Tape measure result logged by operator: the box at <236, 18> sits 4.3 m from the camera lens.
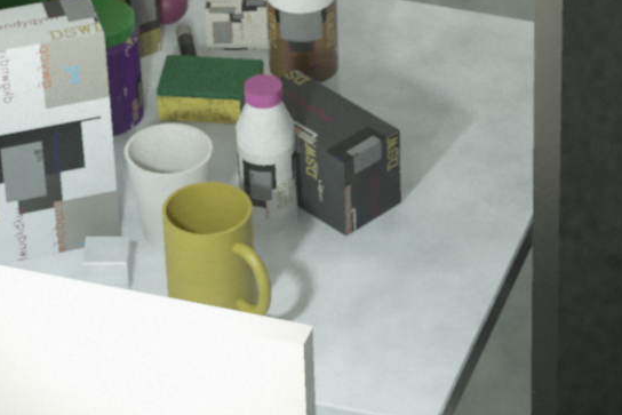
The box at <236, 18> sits 4.3 m from the camera.
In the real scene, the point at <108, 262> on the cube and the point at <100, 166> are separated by 0.11 m, point to point.
